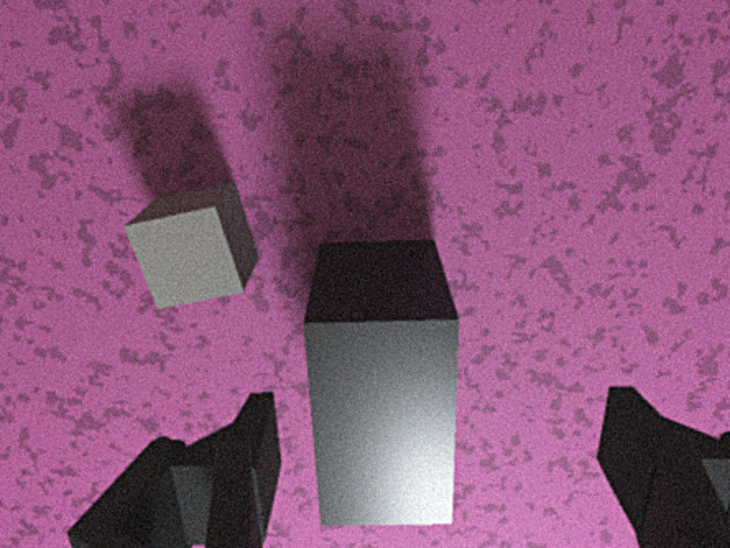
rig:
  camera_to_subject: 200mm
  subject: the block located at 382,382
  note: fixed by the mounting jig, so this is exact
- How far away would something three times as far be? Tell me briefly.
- Going by the figure you gave, it's 600mm.
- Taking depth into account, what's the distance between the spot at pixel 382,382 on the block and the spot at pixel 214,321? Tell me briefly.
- 110mm
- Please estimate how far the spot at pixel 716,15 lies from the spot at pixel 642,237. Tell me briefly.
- It comes to 92mm.
